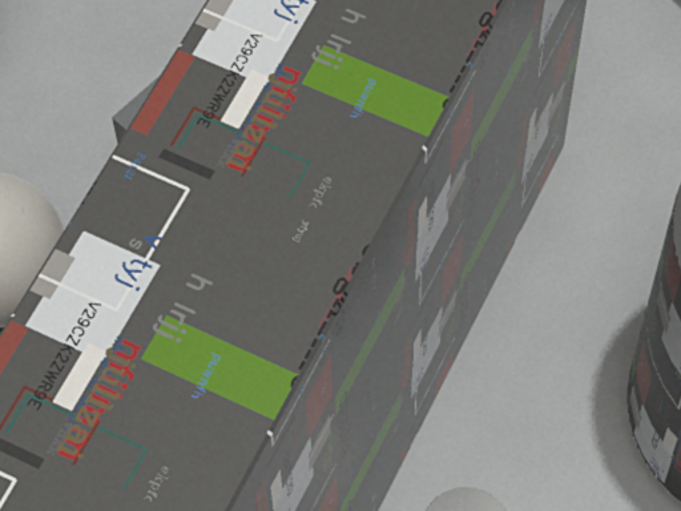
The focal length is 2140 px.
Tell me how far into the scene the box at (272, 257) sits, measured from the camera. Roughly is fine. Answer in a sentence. The box at (272, 257) sits about 0.42 m away.
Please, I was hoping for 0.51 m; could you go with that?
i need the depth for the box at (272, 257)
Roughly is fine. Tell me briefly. Somewhere near 0.42 m.
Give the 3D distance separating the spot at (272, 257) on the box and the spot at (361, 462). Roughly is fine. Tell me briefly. Straight line: 0.1 m.
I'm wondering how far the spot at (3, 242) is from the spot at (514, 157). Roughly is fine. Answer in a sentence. That's roughly 0.14 m.
